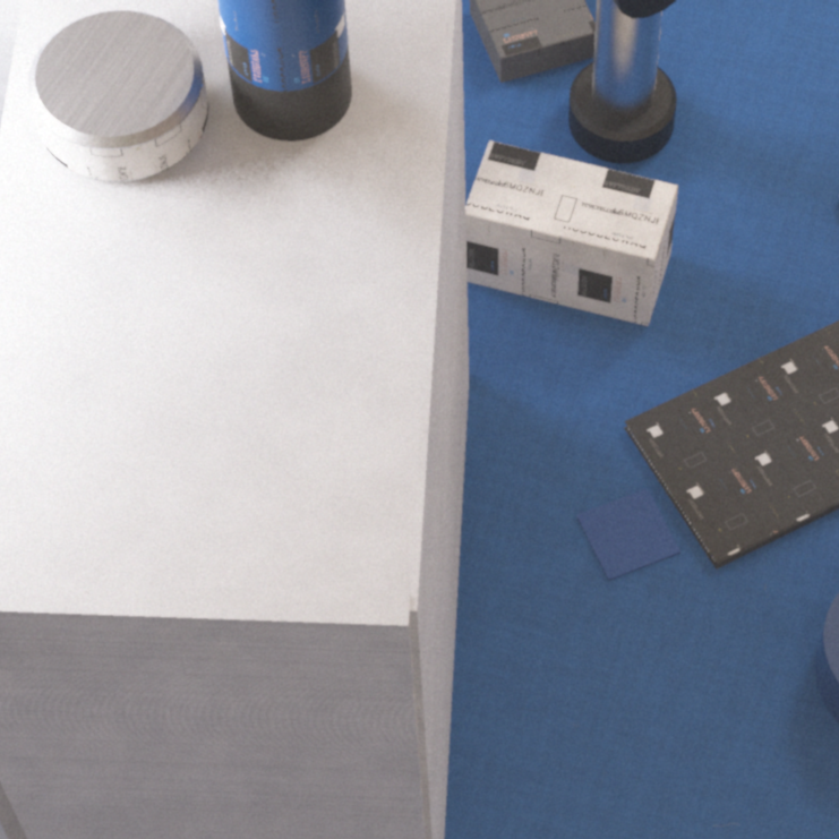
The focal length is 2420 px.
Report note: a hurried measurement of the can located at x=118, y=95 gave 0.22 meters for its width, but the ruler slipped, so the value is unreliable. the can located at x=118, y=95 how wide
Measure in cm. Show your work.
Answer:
Distance from the camera ≈ 117.2 cm
Edge pixels: (34, 117), (203, 74)
Apparent span = √((203 − 34)² + (117 − 74)²) = 174 px
Physical span = distance from the camera × apparent span ÷ focal length = 117.2 × 174 ÷ 2420 = 8.4 cm
